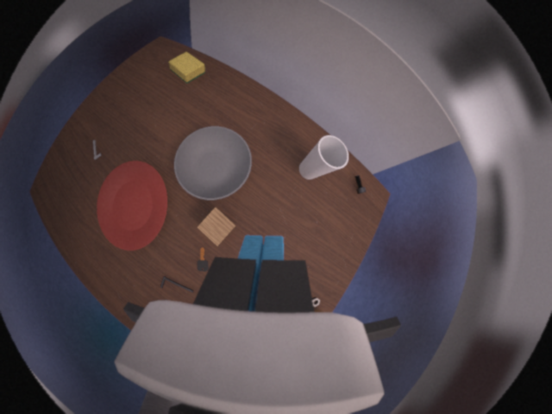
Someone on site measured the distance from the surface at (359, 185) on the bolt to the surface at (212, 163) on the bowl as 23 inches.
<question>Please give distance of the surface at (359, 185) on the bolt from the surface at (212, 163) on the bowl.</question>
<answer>23 inches</answer>
